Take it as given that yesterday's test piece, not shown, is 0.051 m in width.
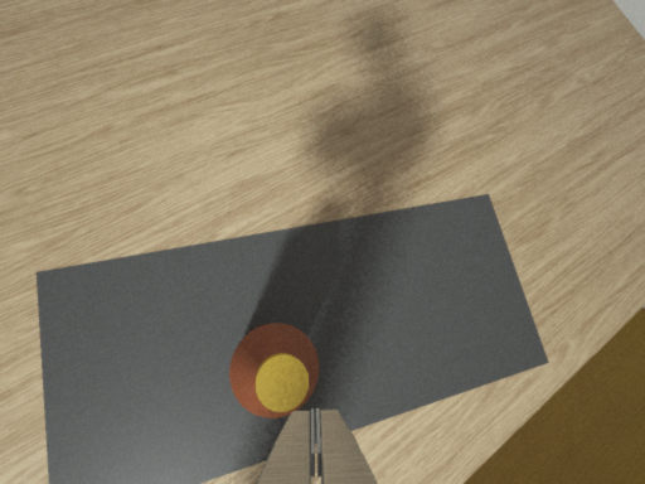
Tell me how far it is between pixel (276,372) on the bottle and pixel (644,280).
0.635 m

